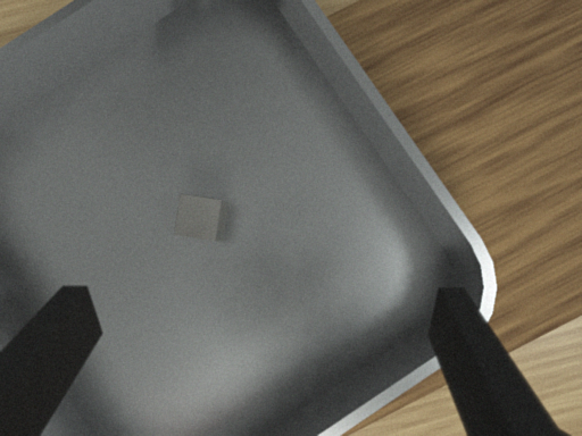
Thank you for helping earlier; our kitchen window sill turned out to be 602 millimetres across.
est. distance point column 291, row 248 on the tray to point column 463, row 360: 166 millimetres
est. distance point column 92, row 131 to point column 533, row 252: 292 millimetres
